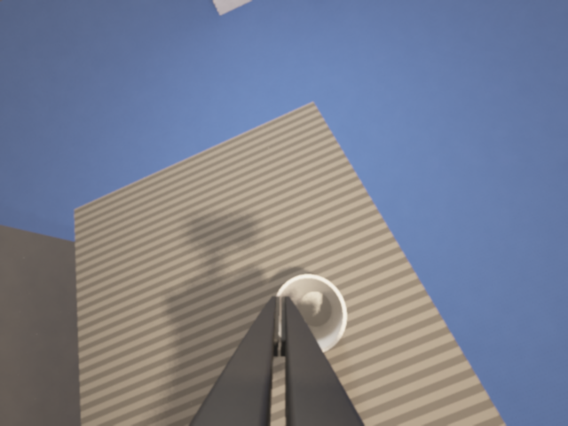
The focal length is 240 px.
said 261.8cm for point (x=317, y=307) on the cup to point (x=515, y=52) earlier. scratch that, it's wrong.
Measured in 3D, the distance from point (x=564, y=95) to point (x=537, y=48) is 34.9cm.
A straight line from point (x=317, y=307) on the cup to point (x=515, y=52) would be 196.2cm long.
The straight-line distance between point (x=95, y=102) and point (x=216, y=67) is 102.8cm.
